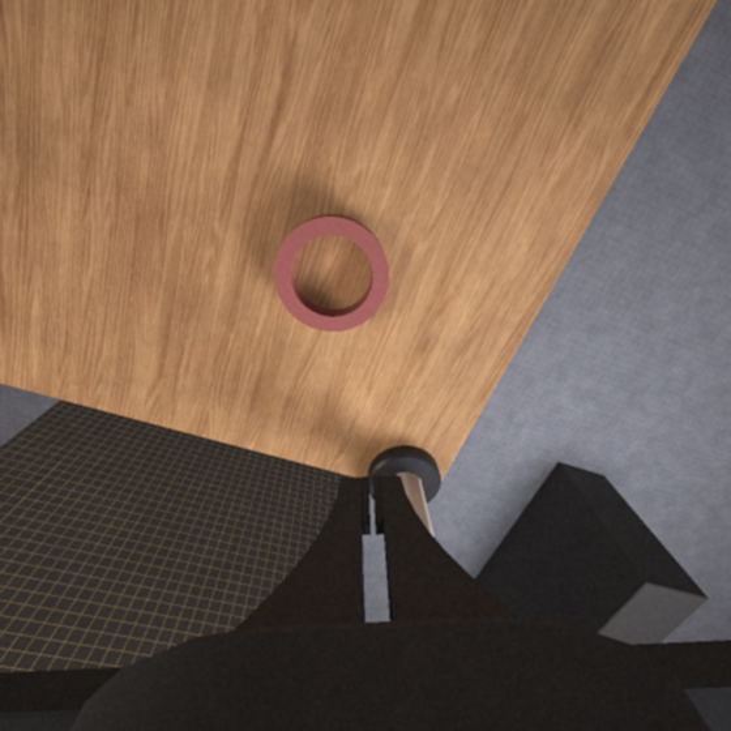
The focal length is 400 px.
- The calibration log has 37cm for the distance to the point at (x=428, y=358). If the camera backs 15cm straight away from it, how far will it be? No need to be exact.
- 52cm
